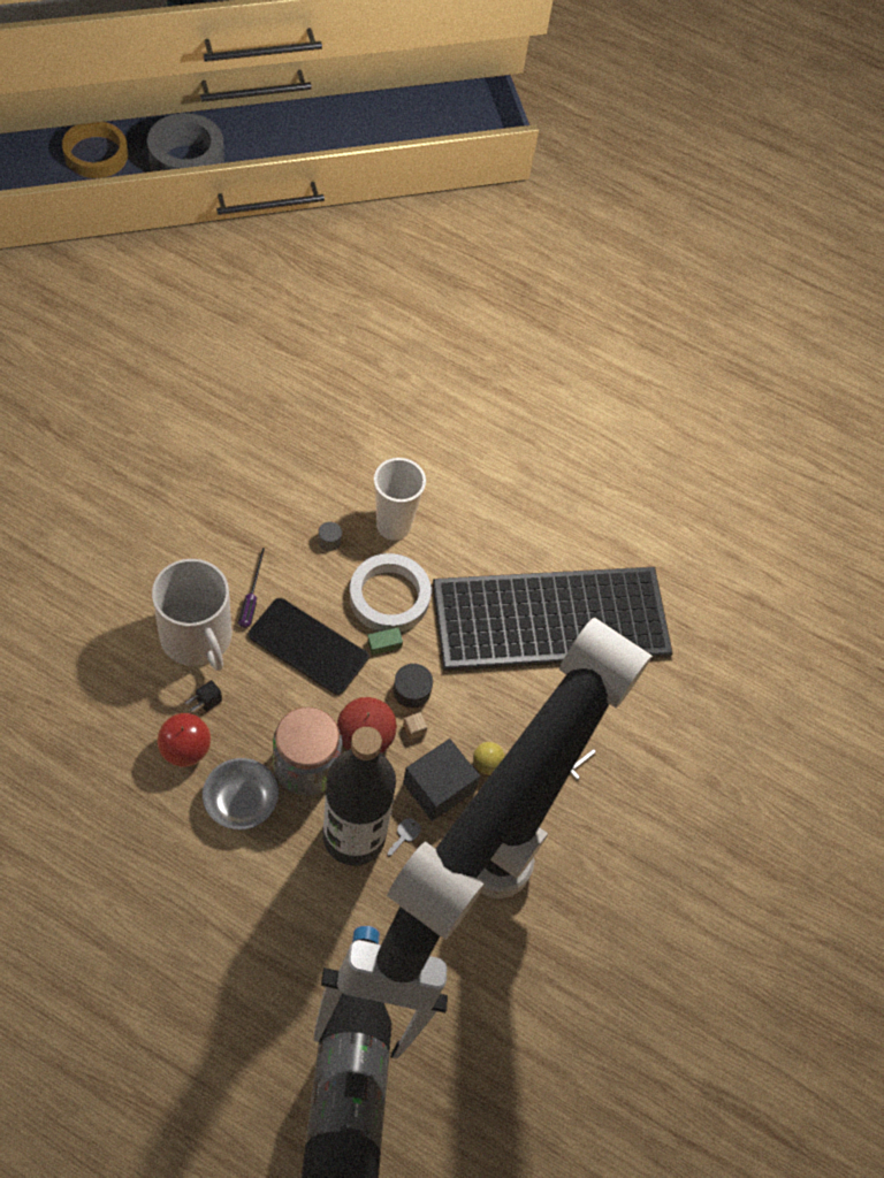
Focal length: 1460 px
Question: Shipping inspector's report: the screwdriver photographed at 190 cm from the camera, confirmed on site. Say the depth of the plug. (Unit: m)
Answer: 1.81 m.

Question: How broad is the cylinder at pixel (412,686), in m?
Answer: 0.05 m.

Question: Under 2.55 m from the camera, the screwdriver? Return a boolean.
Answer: True

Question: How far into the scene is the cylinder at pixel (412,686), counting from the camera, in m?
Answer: 1.85 m.

